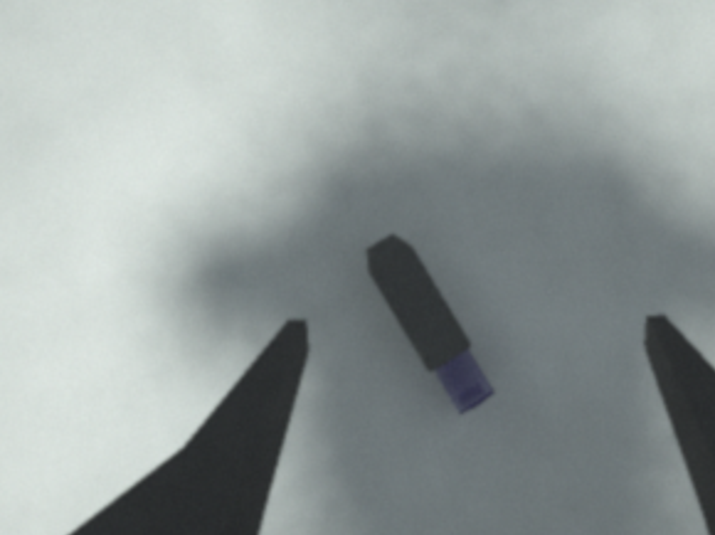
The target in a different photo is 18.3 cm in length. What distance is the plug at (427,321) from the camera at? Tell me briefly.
25.8 cm from the camera.

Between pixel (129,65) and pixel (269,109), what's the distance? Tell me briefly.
Approximately 4.3 cm.

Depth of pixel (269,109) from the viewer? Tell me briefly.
About 27.3 cm from the camera.

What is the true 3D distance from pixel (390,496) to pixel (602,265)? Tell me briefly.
Roughly 9.3 cm.

